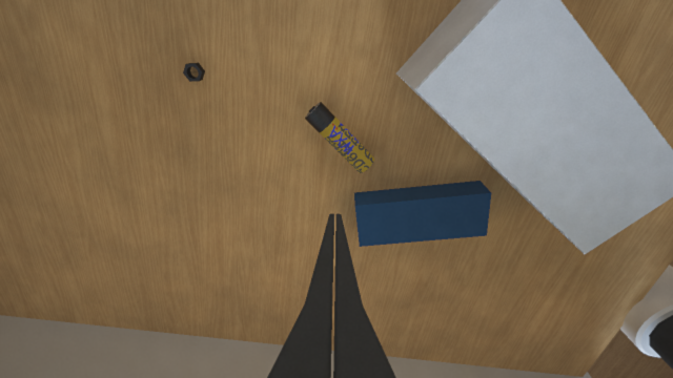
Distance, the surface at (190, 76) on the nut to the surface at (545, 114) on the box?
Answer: 24.6cm
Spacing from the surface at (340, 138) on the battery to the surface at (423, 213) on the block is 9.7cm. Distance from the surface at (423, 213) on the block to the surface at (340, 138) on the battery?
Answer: 9.7cm
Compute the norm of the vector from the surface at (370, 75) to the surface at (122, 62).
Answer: 19.2cm
